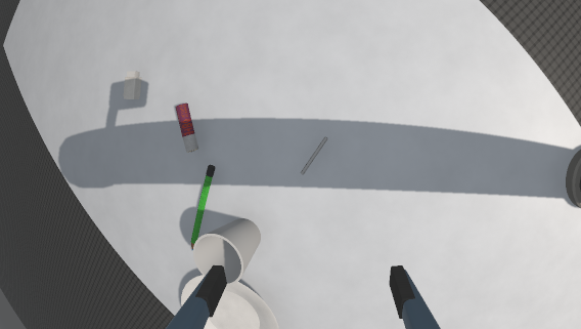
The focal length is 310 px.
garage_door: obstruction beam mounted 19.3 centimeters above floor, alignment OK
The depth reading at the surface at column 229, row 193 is 41.8 centimeters.
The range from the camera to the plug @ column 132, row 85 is 41.9 centimeters.
